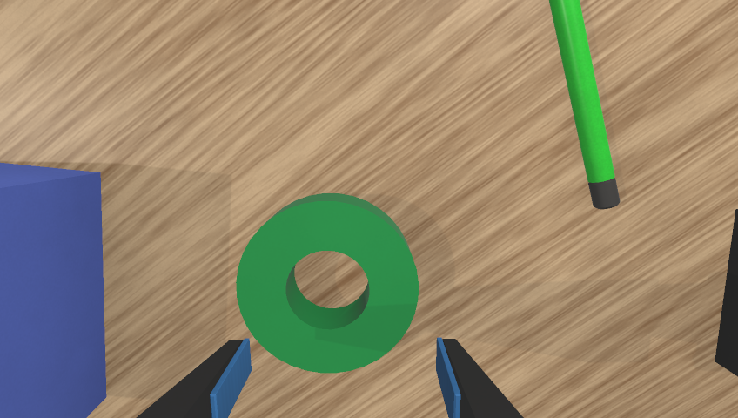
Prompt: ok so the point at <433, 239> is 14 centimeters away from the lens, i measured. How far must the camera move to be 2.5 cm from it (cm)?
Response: 11.5 cm

